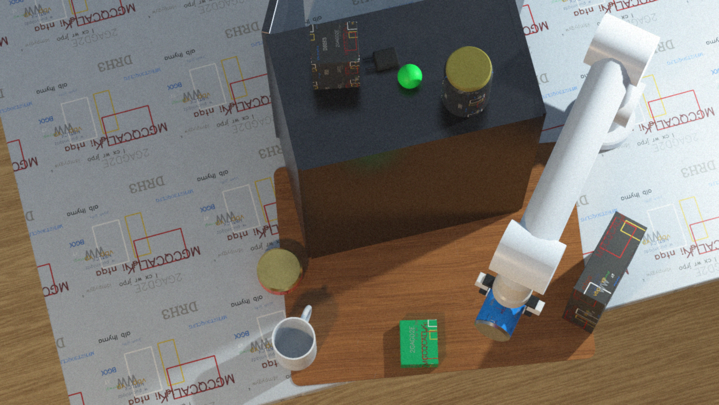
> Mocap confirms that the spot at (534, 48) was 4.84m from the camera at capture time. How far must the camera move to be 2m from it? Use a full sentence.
Going by the figure you gave, it's 2.84m.
